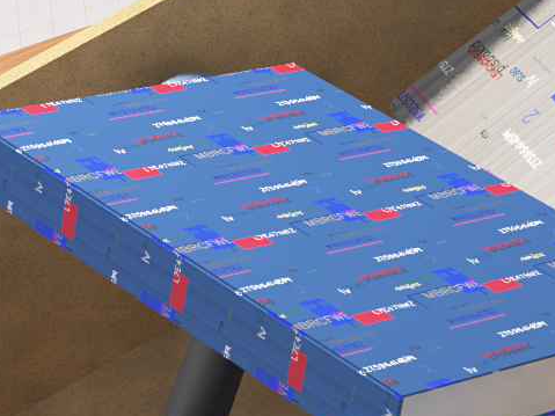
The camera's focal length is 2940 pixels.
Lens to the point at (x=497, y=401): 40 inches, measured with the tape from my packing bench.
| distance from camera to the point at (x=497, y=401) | 40 inches |
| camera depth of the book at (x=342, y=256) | 42.2 inches |
